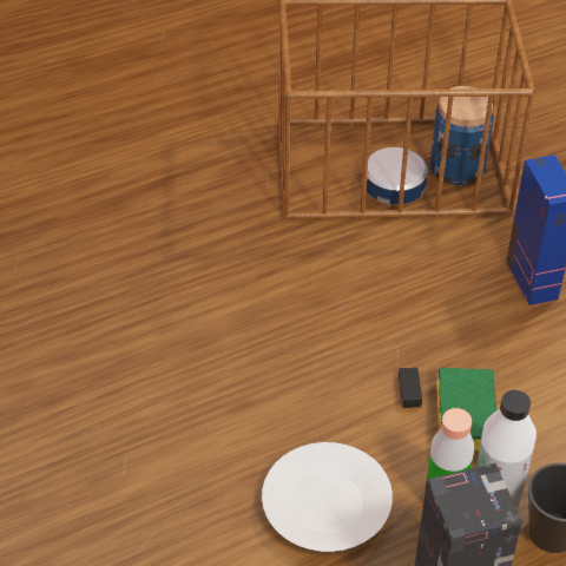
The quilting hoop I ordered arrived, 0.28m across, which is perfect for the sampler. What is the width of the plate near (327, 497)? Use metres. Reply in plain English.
That'd be about 0.14m.
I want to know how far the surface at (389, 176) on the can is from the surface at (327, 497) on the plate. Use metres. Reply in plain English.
I'd say 0.49m.
